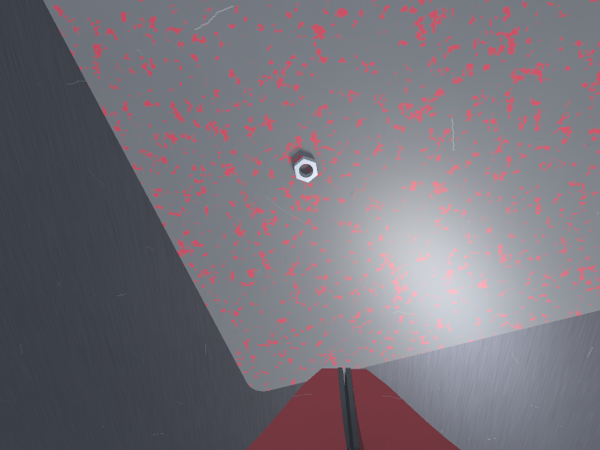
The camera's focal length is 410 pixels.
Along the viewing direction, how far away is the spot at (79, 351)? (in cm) 39.2 centimeters
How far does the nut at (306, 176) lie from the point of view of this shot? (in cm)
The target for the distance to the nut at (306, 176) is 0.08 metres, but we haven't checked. 30.5 centimeters
